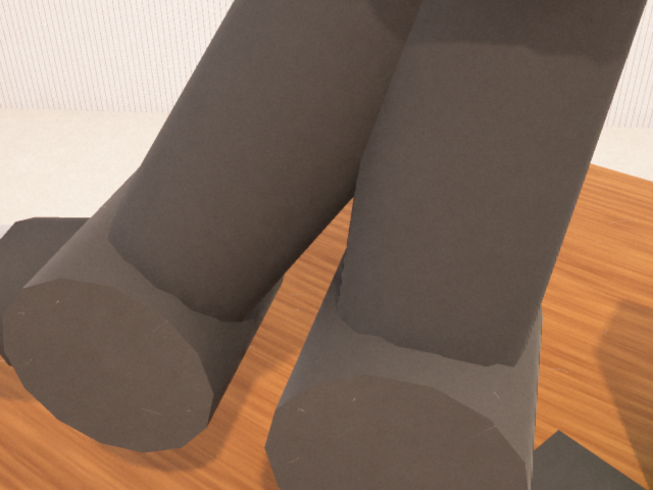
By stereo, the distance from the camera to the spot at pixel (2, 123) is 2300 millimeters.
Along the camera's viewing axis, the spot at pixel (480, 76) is 182 millimeters out.
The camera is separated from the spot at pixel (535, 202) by 203 millimeters.
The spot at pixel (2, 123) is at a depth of 2300 millimeters.
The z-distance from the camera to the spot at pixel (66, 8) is 2192 millimeters.
